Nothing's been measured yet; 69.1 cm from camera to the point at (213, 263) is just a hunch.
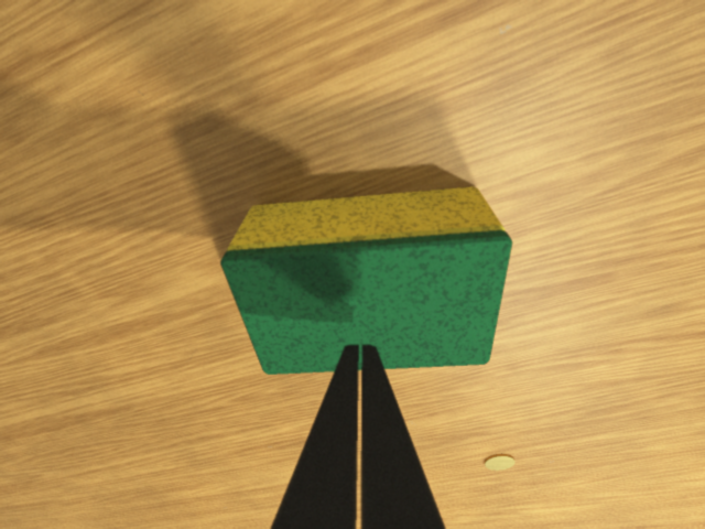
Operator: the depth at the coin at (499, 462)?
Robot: 26.8 cm
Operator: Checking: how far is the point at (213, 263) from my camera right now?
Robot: 16.6 cm
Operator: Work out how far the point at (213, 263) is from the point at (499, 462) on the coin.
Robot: 25.6 cm
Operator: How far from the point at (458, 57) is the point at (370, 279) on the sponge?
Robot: 7.8 cm
